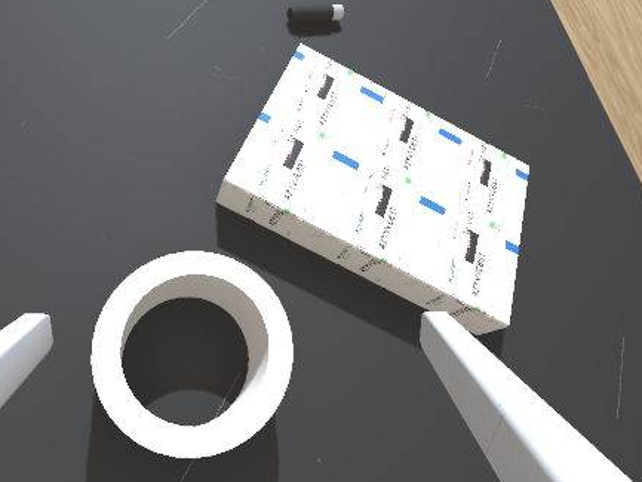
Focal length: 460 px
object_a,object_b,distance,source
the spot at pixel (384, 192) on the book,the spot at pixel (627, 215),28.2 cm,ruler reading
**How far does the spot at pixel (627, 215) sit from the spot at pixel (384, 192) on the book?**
28.2 cm

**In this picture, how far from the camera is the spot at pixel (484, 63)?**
49.1 cm

